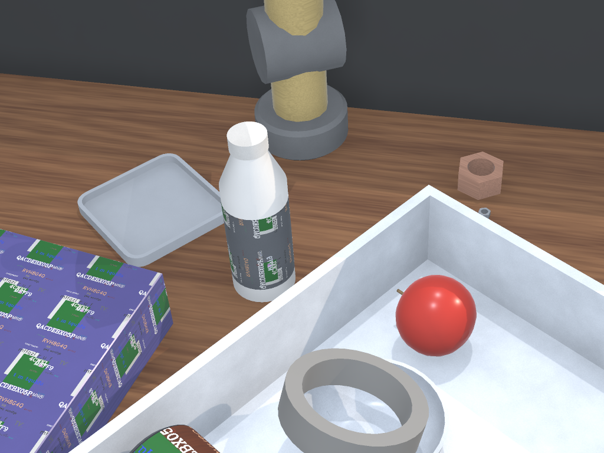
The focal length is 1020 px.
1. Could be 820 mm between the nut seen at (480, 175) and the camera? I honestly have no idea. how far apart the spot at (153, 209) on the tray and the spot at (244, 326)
about 242 mm
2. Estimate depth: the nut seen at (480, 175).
about 935 mm
